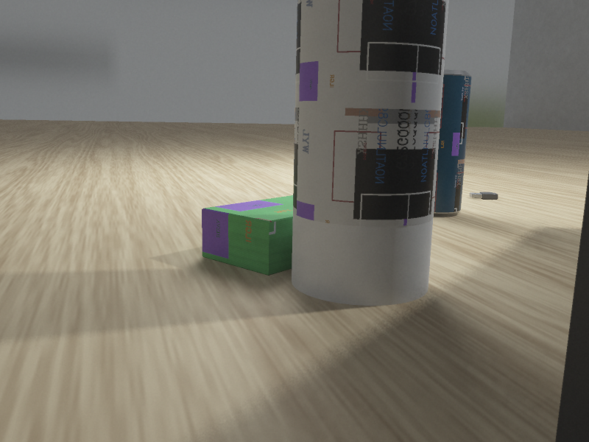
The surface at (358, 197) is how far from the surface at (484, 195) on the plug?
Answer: 0.416 meters
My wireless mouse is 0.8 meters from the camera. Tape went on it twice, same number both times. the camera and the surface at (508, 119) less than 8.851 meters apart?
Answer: yes
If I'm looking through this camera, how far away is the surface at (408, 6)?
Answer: 0.248 meters
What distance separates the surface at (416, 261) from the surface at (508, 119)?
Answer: 5.783 meters
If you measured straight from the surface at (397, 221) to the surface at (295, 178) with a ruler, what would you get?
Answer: 0.059 meters
